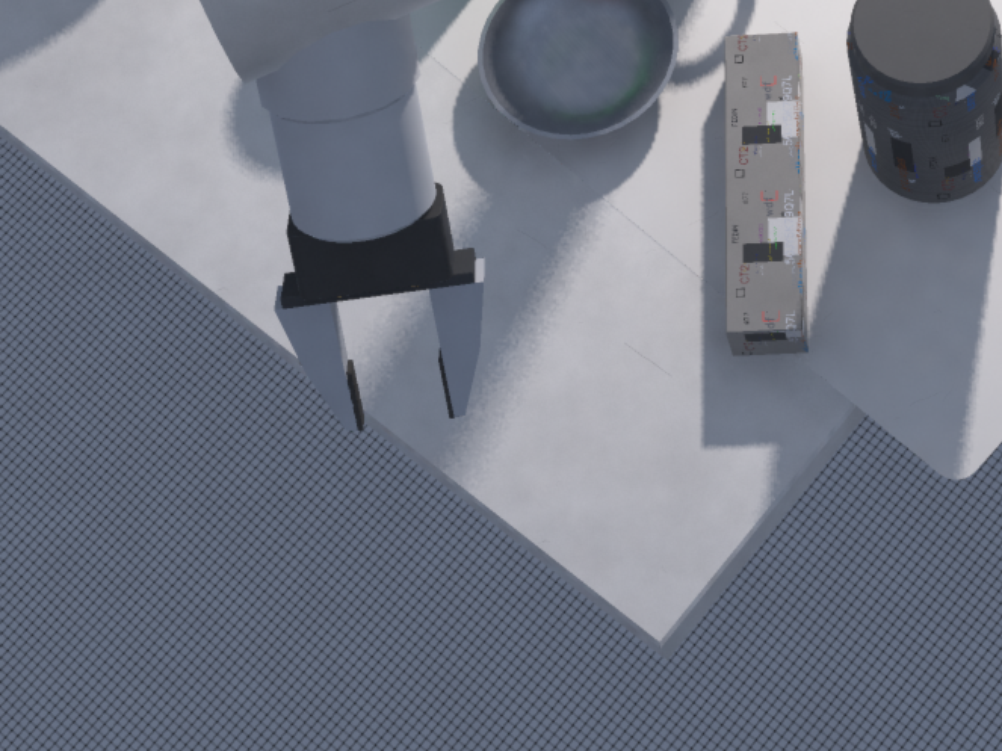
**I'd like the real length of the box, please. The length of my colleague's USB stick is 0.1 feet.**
around 0.6 feet

